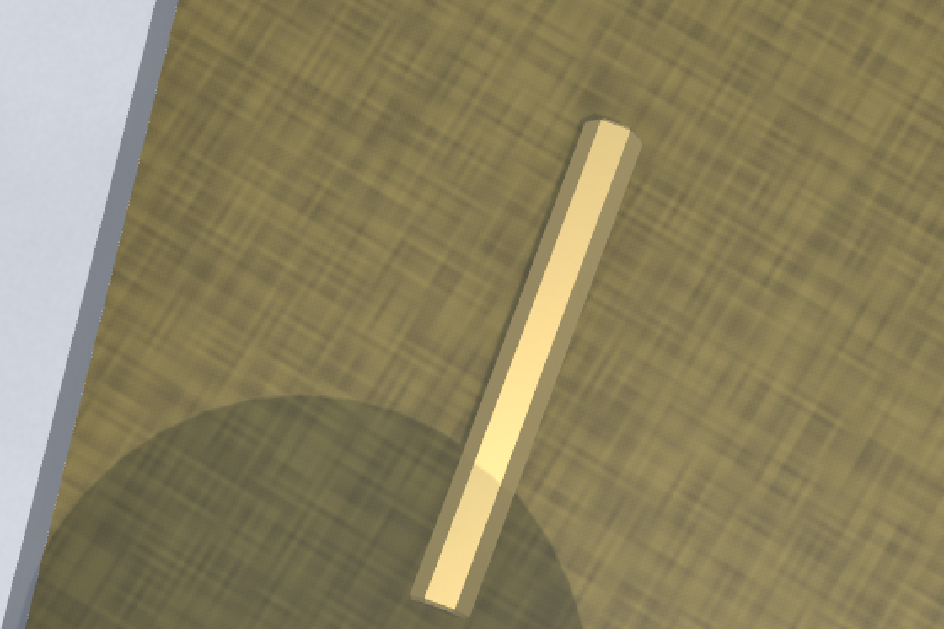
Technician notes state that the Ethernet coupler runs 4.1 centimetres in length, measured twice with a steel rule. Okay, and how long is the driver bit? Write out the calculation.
Depth: about 25.9 cm
Opposite edges: (438, 609), (615, 124)
Size in the image = sqrt((615 - 438)^2 + (609 - 124)^2) = 516 px
Focal length: about 2140 px
Actual size = depth * size in the image / focal length = 25.9 * 516 / 2140 = 6.2 cm
